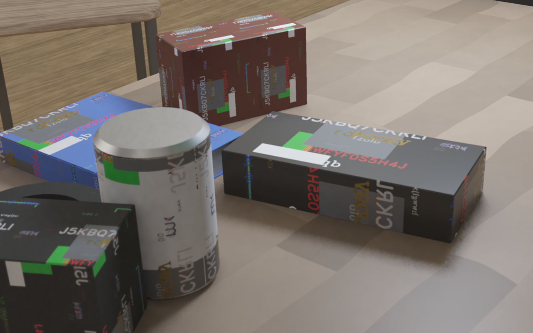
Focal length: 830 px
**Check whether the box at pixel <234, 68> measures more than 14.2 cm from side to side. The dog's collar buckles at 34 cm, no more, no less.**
no

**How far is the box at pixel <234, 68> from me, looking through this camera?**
approx. 78 cm

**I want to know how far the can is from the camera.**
approx. 50.4 cm

